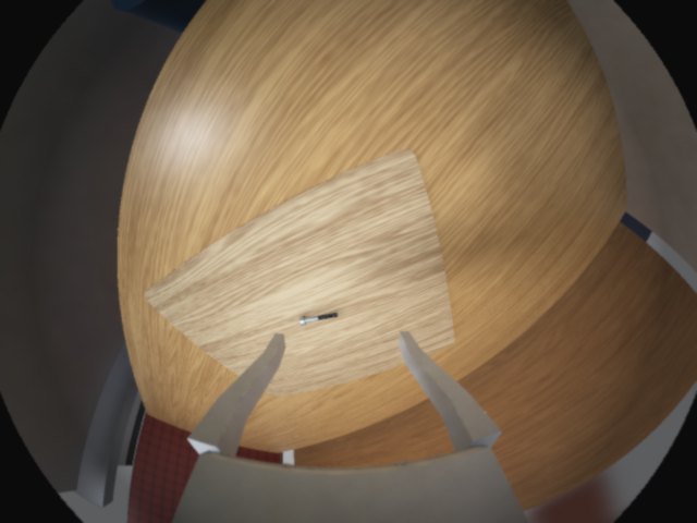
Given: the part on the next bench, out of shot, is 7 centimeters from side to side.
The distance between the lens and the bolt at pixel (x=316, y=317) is 25 centimeters.
